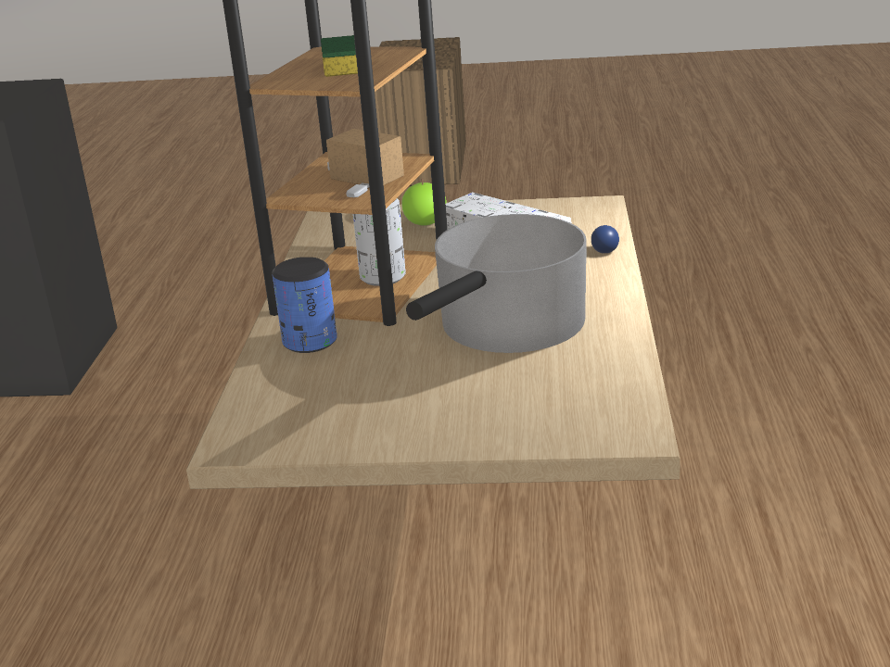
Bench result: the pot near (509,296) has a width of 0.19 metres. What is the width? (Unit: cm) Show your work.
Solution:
Real span ~ 19.0 cm (as stated)
So the width is 19.0 cm.
